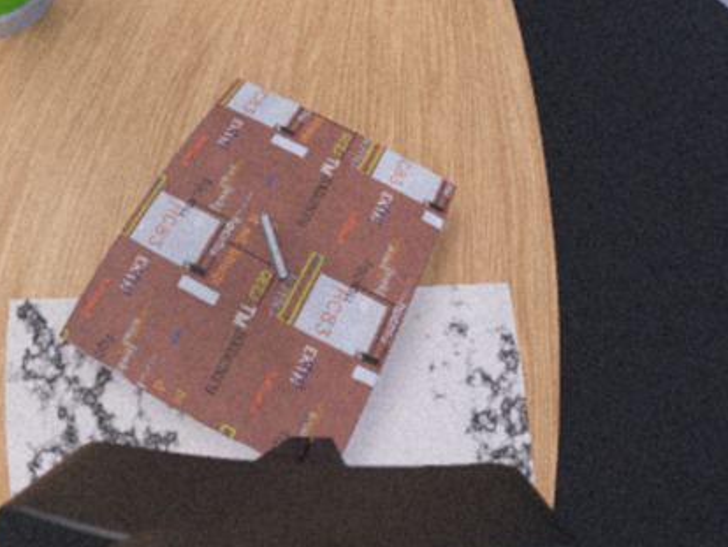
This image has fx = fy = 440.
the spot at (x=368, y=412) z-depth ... 26.1 centimetres
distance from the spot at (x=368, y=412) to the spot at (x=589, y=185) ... 155 centimetres
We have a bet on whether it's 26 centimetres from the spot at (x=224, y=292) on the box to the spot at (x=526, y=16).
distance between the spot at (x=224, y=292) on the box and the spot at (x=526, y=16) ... 213.6 centimetres
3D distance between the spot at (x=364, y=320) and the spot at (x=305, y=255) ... 5.1 centimetres
